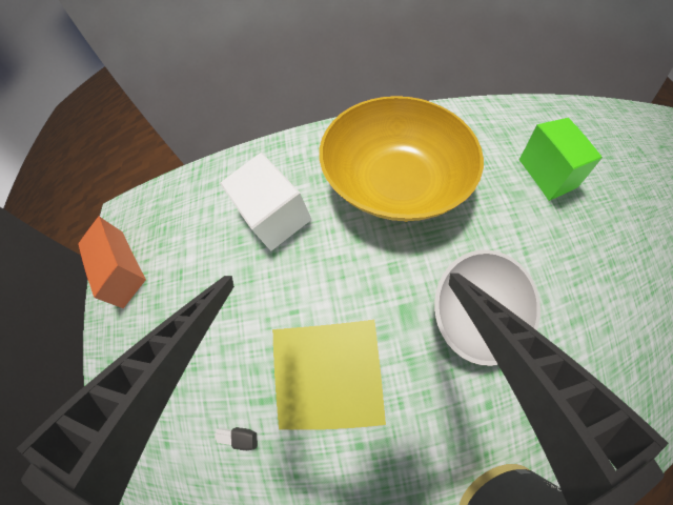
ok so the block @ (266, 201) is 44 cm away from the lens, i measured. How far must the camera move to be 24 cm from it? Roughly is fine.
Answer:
20 cm
